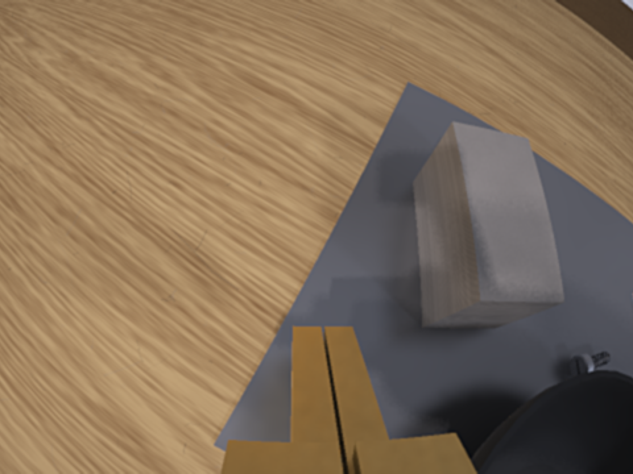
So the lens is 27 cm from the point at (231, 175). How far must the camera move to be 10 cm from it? That would be 17 cm.
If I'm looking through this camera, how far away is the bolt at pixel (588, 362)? Depth: 22.6 cm.
